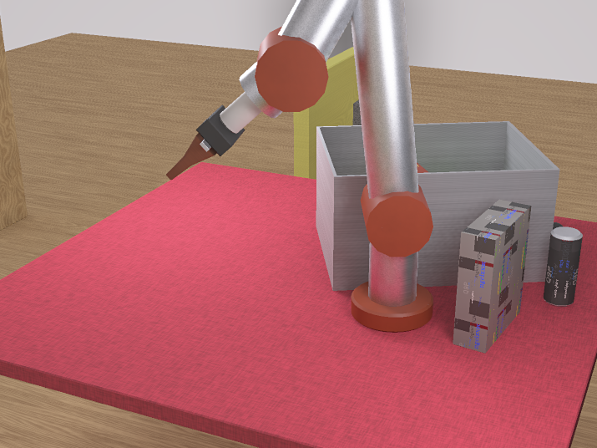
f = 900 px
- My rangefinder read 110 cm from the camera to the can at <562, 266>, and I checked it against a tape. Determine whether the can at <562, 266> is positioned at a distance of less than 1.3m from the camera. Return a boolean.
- True
